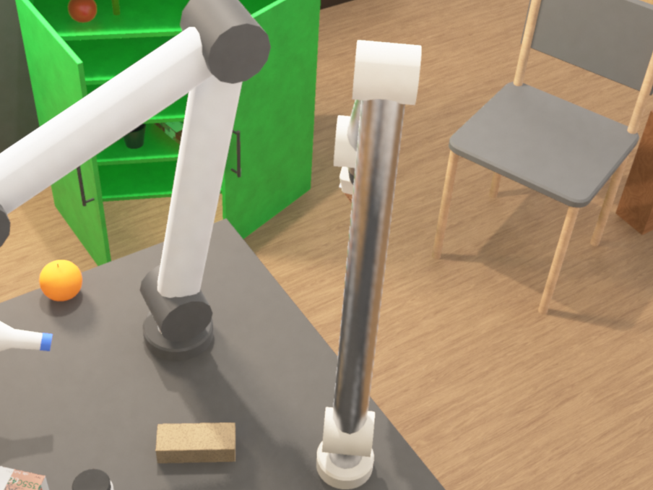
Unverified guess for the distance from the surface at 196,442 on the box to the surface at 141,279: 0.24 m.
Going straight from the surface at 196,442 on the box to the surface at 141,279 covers 0.46 m.
